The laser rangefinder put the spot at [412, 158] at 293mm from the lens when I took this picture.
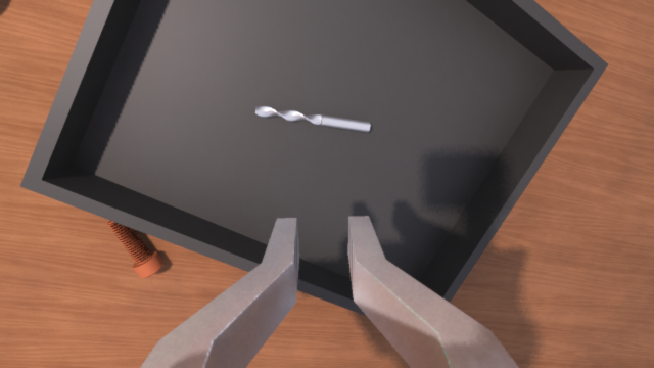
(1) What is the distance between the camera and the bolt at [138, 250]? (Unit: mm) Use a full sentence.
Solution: The camera is separated from the bolt at [138, 250] by 260mm.
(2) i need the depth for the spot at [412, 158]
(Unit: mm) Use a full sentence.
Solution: Relative to the camera, the spot at [412, 158] sits at a depth of 293mm.
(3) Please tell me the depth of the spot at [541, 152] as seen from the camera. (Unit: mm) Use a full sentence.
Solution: The z-distance from the camera to the spot at [541, 152] is 272mm.
